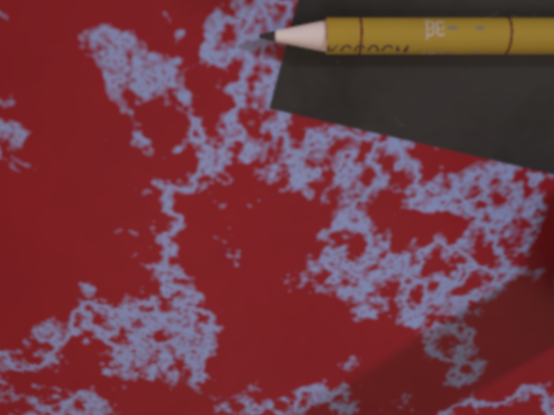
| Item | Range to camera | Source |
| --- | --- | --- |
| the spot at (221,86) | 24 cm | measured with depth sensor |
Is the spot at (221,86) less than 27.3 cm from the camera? yes
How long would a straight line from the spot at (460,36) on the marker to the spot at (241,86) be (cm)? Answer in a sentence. I get 7.3 cm.
